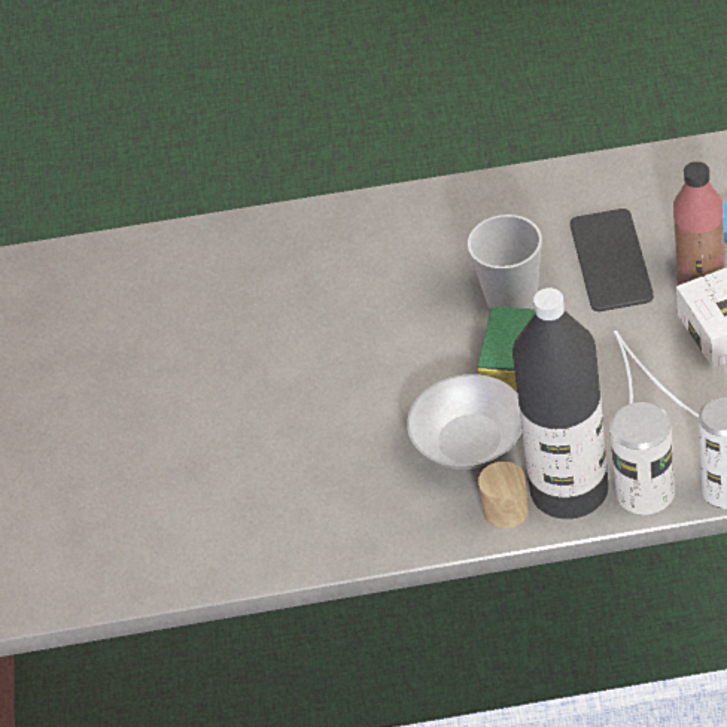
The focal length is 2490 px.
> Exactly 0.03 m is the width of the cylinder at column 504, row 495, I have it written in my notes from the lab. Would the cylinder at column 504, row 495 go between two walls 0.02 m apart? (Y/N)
N
